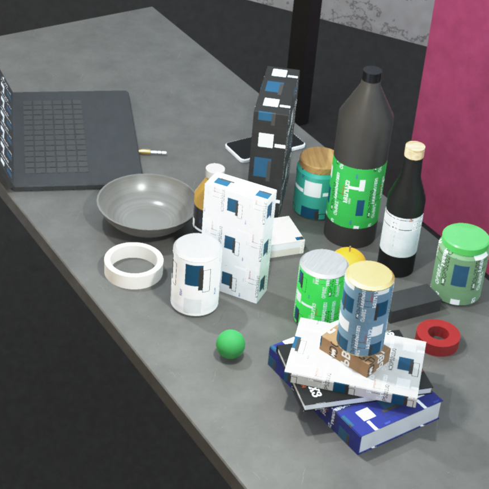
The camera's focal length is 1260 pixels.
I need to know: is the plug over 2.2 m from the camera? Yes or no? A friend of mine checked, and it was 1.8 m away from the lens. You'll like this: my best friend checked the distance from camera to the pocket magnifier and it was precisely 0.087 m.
no
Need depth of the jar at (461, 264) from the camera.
1.5 m
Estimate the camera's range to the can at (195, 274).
1.5 m
